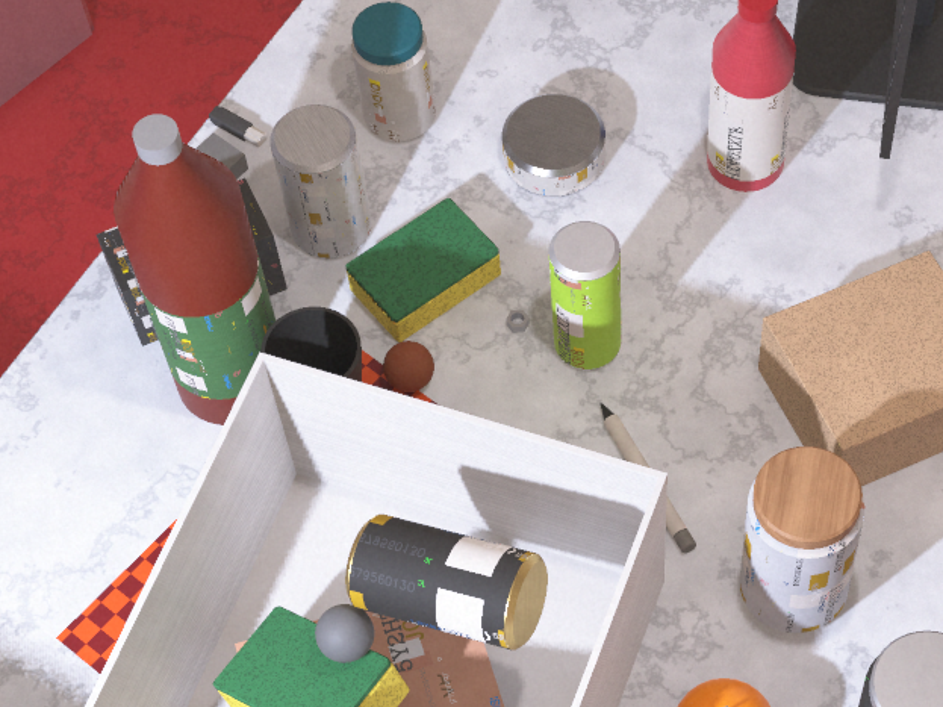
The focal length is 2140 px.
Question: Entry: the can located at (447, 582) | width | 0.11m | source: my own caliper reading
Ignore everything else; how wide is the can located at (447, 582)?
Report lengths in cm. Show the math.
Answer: True size ~ 11.0 cm (given)
So the width is 11.0 cm.
